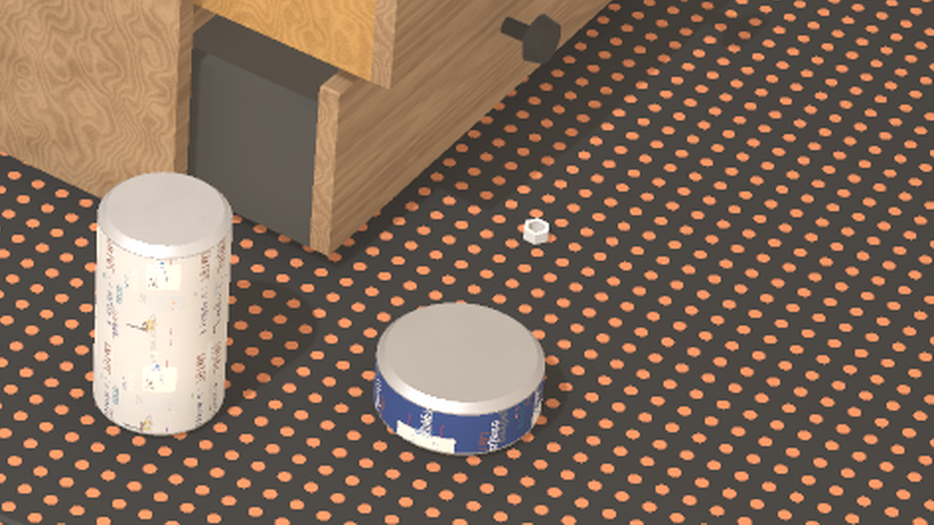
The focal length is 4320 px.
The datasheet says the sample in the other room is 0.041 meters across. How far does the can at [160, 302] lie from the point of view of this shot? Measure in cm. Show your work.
Physical size ~ 6.5 cm
Edges: (95, 302), (227, 305)
Apparent size = sqrt((227 - 95)**2 + (305 - 302)**2) = 132 px
Depth = focal length * physical size / apparent size = 4320 * 6.5 / 132 = 212.7 cm
